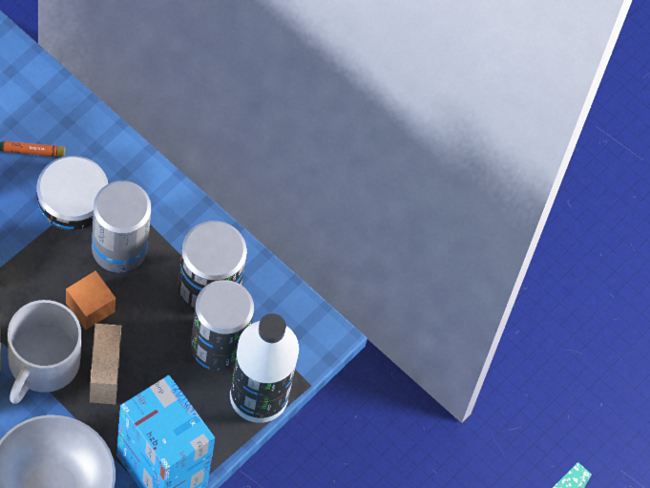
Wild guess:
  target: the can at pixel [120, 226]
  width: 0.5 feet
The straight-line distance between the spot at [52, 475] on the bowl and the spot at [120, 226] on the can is 1 foot.
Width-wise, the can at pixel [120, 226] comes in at 0.2 feet.
